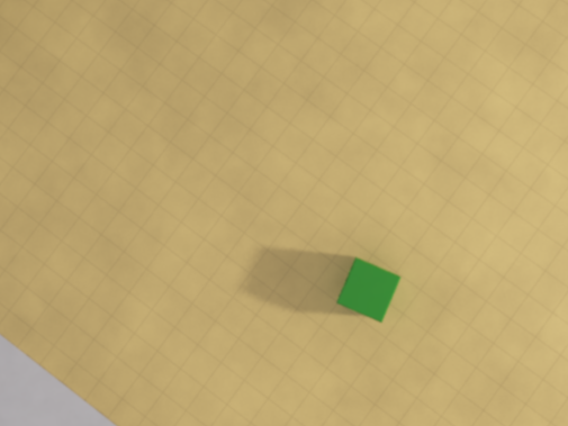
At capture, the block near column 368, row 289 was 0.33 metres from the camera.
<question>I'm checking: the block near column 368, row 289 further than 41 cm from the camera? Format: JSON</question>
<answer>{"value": false}</answer>
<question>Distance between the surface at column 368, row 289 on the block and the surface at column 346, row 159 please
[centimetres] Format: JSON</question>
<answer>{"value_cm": 8}</answer>
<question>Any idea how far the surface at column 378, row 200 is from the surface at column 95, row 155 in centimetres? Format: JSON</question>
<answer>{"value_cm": 17.2}</answer>
